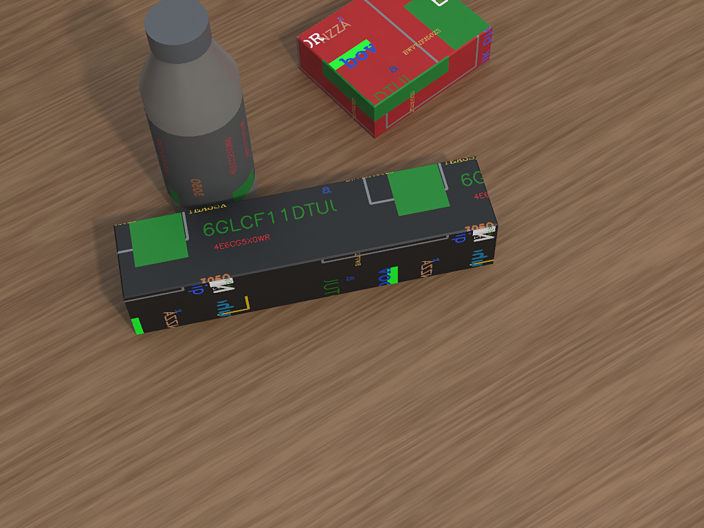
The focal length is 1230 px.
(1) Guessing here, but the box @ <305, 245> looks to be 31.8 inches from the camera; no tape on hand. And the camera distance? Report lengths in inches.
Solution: roughly 24.5 inches
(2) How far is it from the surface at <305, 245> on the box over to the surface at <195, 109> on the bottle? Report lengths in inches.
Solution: roughly 3.5 inches
